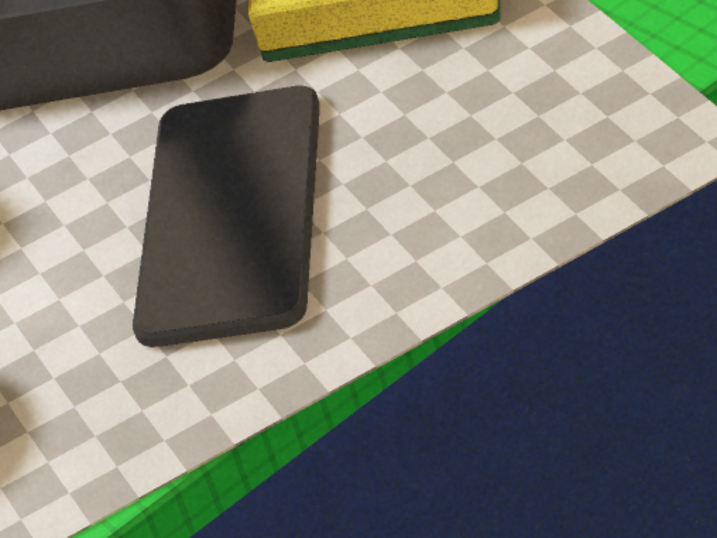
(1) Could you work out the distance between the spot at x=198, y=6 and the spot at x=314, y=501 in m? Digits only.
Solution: 1.17
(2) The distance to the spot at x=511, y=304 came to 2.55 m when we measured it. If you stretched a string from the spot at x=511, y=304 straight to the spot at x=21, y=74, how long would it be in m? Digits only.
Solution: 1.28
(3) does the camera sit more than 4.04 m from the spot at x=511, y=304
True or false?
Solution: False
